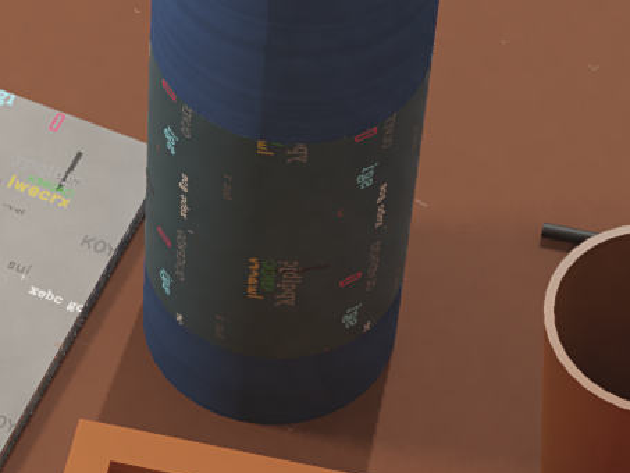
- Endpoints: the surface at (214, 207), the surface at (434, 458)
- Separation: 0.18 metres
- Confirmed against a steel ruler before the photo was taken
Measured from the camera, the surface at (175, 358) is 1.54 metres away.
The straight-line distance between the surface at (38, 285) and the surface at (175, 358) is 0.08 metres.
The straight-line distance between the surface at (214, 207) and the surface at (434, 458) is 0.18 metres.
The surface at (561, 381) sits 1.42 metres from the camera.
